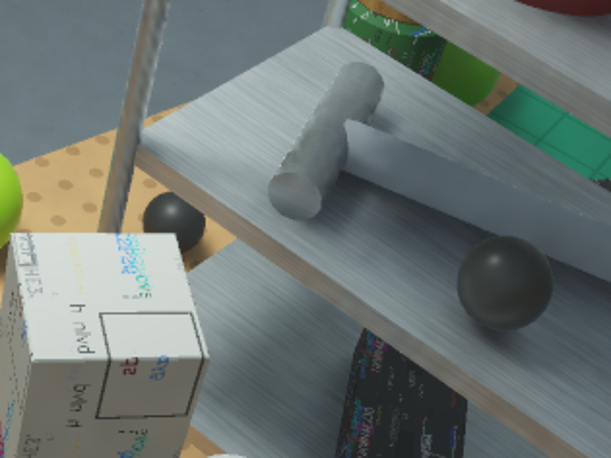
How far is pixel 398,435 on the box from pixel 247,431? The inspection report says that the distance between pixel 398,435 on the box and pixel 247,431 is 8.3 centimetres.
8.3 centimetres.

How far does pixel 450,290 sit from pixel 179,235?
Roughly 23.7 centimetres.

